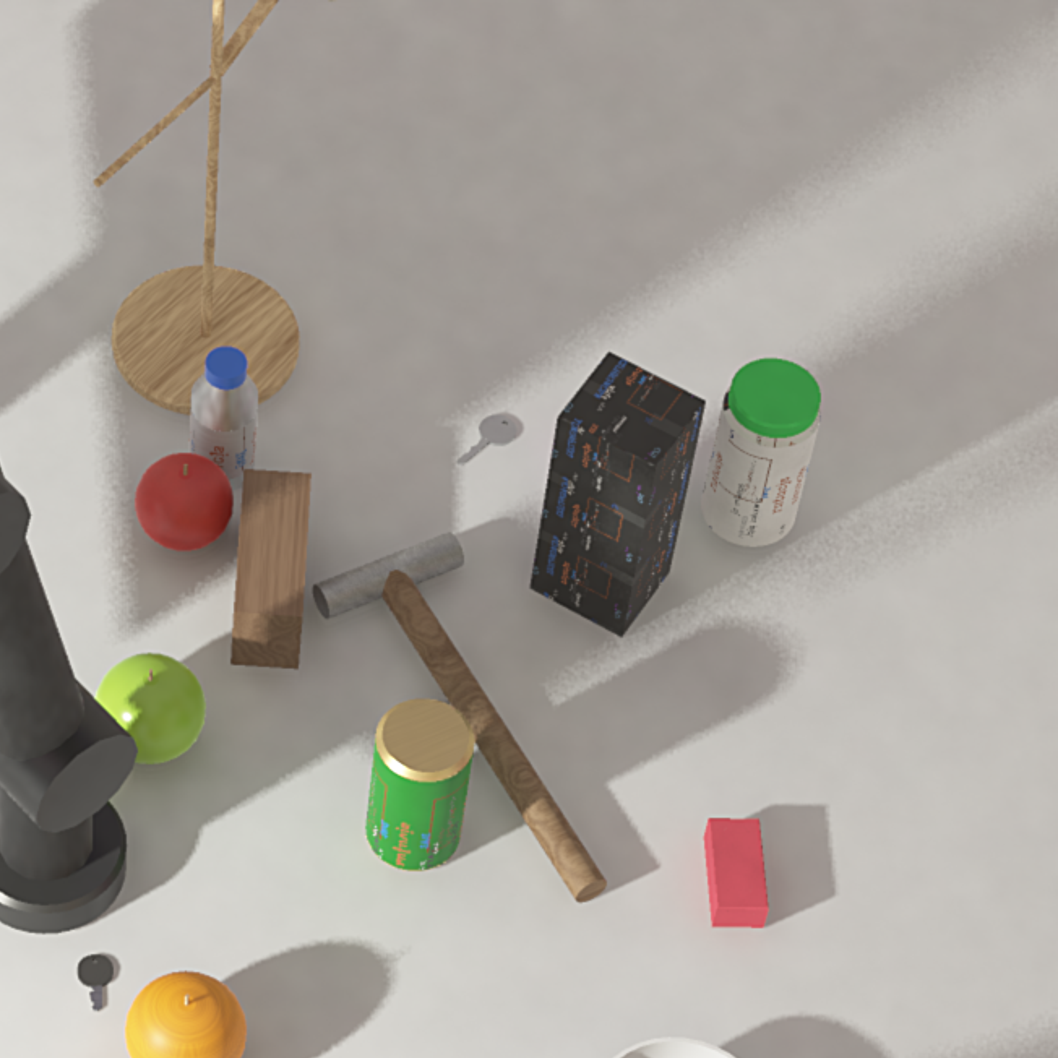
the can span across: 0.06 meters
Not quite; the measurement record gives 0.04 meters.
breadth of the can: 0.04 meters
